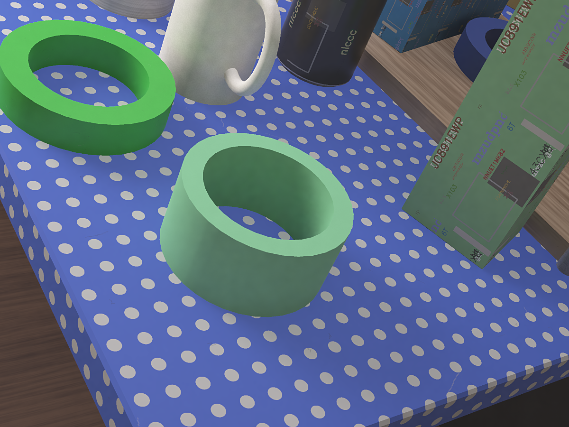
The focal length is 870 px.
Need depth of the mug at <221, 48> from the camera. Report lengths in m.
roughly 0.575 metres
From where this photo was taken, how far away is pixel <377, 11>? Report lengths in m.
roughly 0.641 metres
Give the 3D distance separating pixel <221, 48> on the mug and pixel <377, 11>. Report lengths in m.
roughly 0.135 metres
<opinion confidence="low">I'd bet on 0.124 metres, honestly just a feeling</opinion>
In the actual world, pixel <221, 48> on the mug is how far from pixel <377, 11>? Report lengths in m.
roughly 0.135 metres
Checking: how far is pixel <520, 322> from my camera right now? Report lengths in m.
roughly 0.544 metres
